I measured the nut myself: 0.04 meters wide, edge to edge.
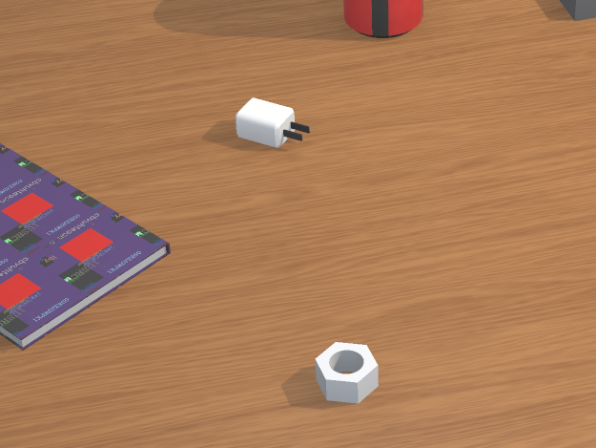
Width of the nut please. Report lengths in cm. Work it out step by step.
Physical size = 4.0 cm (from the question)
No estimate is needed, so the answer is 4.0 cm.
